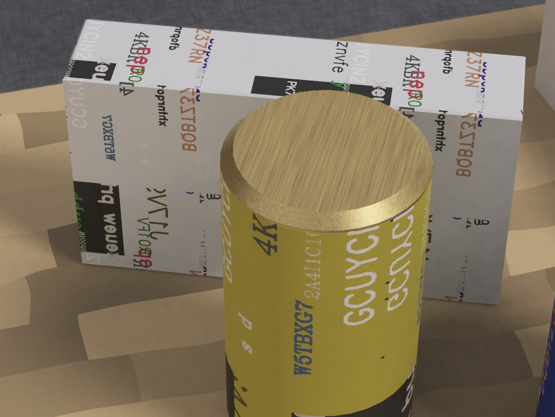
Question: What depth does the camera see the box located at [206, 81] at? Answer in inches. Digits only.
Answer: 23

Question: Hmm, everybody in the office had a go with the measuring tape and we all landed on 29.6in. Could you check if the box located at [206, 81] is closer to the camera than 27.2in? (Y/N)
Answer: N

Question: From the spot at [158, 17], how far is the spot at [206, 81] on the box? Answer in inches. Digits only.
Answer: 77.6

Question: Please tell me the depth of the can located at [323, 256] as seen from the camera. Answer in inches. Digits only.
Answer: 25.1

